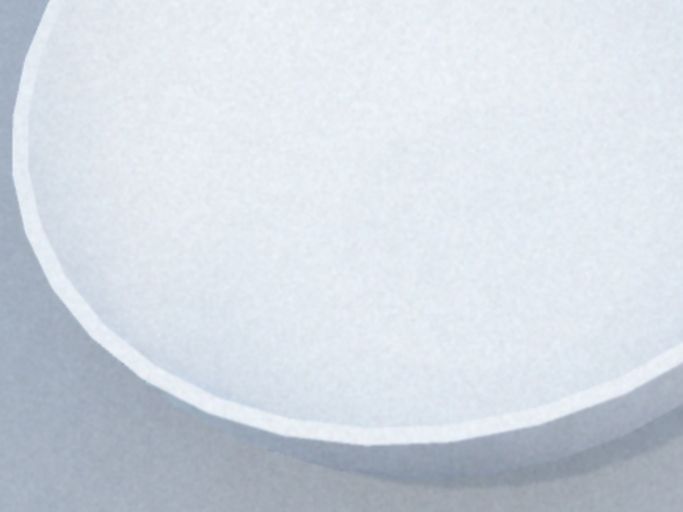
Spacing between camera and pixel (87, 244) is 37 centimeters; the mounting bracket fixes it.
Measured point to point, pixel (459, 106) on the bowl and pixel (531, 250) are 4 centimeters apart.
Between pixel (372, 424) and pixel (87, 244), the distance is 6 centimeters.
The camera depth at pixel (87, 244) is 37 centimeters.
